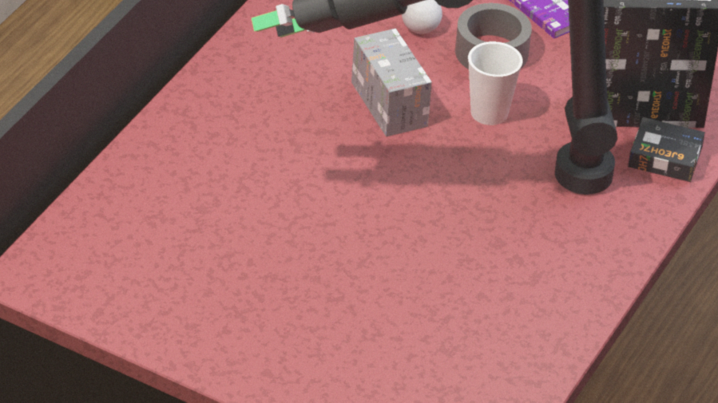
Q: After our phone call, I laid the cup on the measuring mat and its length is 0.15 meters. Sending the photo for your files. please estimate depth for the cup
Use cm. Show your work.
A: Actual span ≈ 15.0 cm (from the question)
Edges: (495, 42), (495, 124)
Span in pixels = 124 − 42 = 82 px
Focal length ≈ 2740 px
Distance from the camera = focal length × actual span / span in pixels = 2740 × 15.0 / 82 = 501.2 cm
